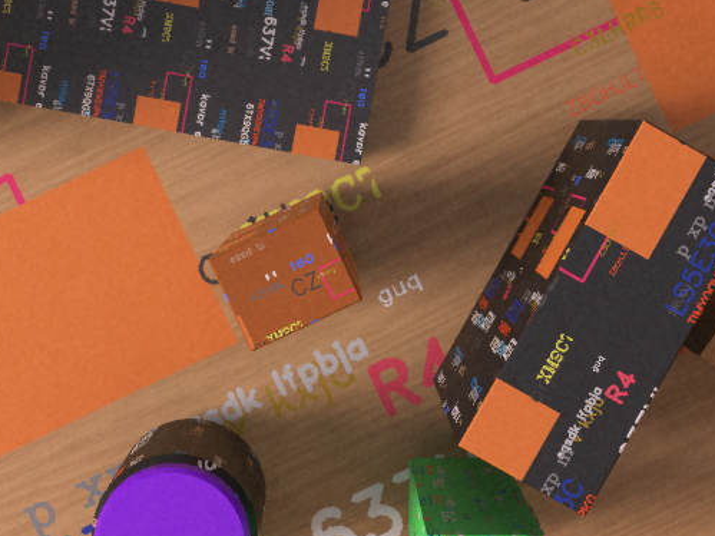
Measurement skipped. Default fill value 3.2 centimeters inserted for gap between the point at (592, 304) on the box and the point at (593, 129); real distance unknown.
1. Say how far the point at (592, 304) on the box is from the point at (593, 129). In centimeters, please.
They're about 14.8 centimeters apart.
